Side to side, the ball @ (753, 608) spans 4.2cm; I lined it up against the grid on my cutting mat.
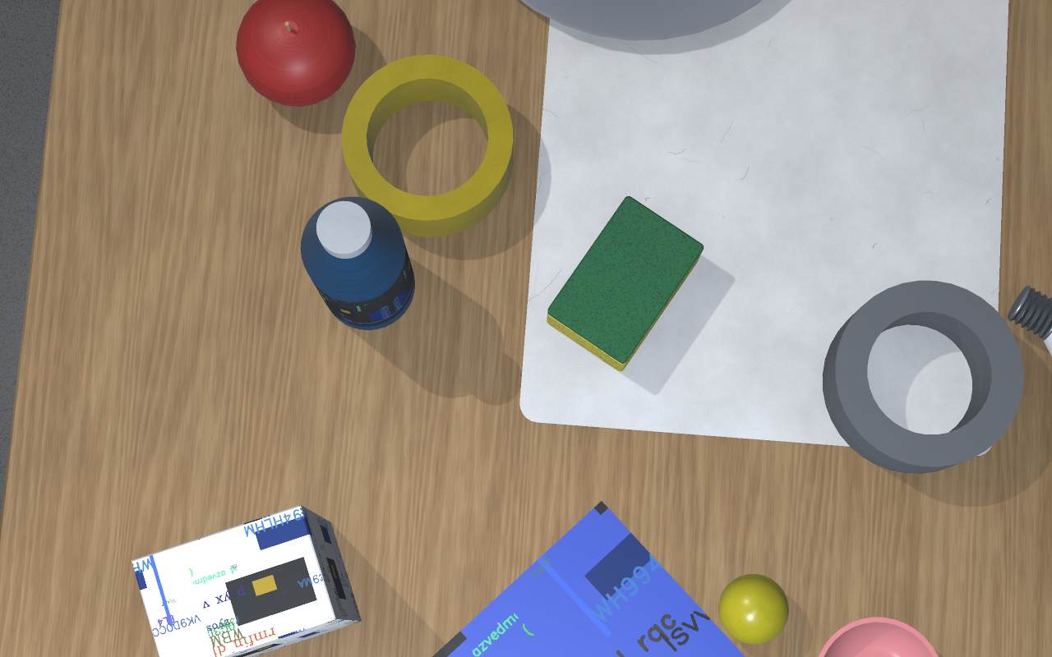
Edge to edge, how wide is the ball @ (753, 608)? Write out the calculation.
Real size = 4.2 cm (from the question)
There's nothing to calculate: the width is 4.2 cm.
